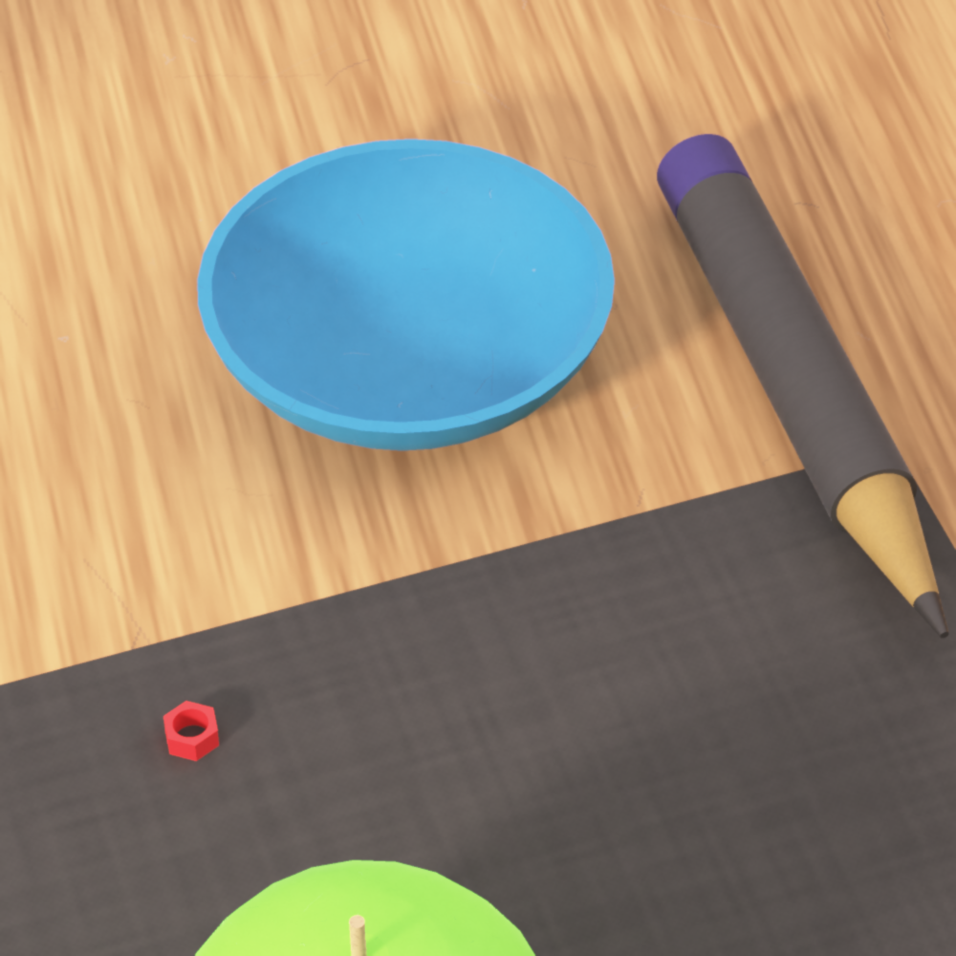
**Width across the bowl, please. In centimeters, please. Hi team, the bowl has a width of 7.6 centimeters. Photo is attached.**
7.6 centimeters.

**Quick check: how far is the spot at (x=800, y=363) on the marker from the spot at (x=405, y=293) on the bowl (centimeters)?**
8 centimeters.

